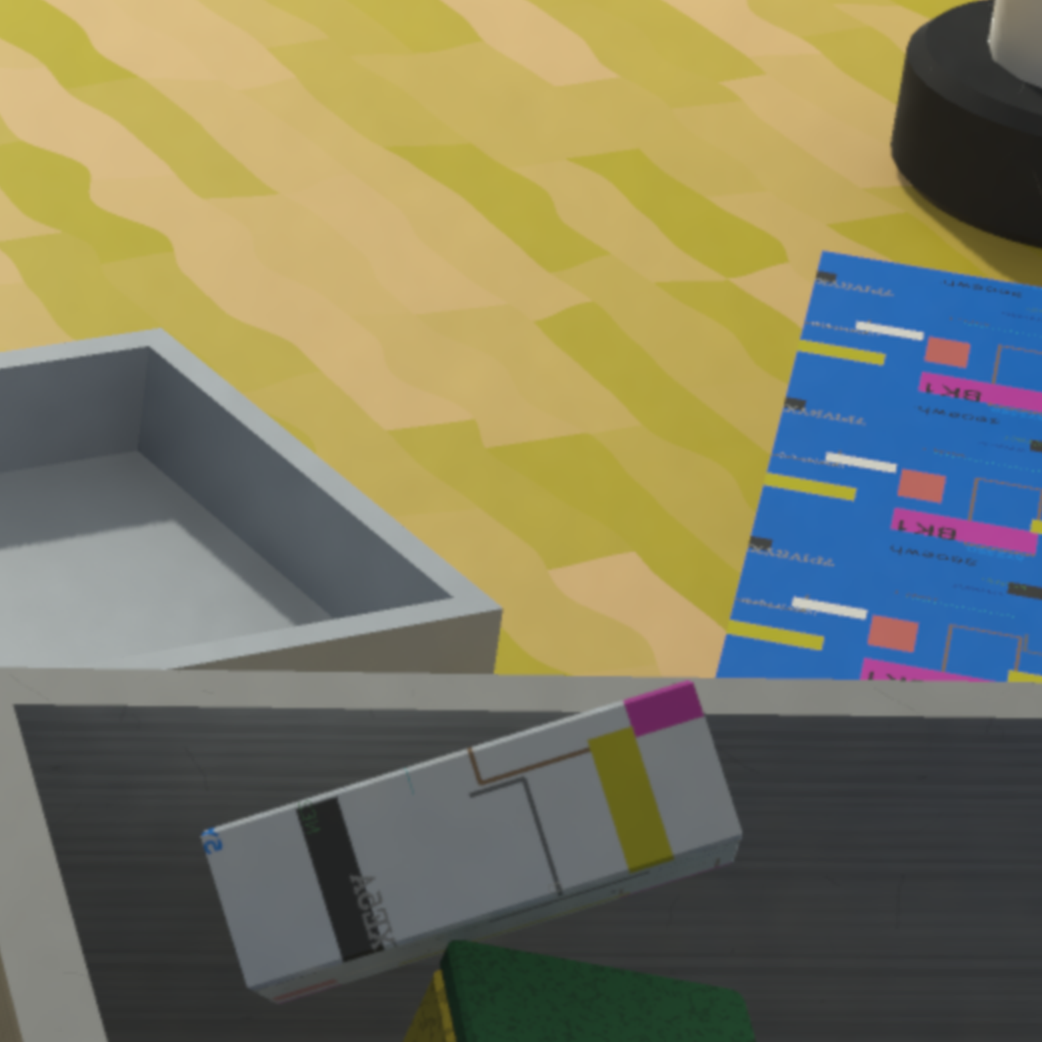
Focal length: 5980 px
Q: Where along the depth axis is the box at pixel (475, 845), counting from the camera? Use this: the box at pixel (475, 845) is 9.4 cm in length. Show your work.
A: Actual size ≈ 9.4 cm (your figure)
Endpoints: (229, 921), (721, 767)
Apparent size = √((721 - 229)² + (921 - 767)²) = 516 px
Depth = focal length × actual size / apparent size = 5980 × 9.4 / 516 = 108.9 cm
